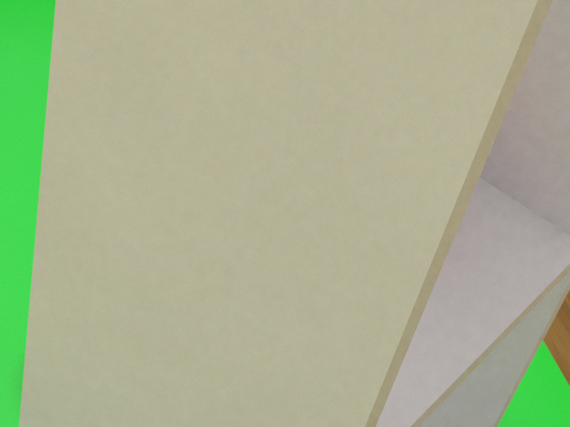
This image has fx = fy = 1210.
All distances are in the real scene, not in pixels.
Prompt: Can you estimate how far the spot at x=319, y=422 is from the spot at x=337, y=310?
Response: approx 2.3 inches

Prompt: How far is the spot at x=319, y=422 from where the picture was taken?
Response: Roughly 17.8 inches from the viewpoint.

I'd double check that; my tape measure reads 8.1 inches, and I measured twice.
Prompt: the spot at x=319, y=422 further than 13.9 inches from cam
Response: No.

